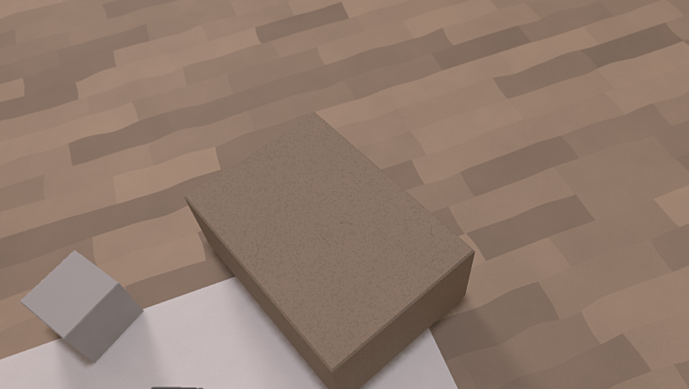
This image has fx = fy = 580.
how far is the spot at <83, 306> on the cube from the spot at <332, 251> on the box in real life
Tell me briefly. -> Straight line: 0.103 meters.
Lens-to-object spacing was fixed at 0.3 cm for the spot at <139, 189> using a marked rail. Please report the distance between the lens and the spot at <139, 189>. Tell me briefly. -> About 0.3 meters, going by the photo. Is 0.3 cm a typo?
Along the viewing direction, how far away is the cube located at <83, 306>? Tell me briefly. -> About 0.23 meters.
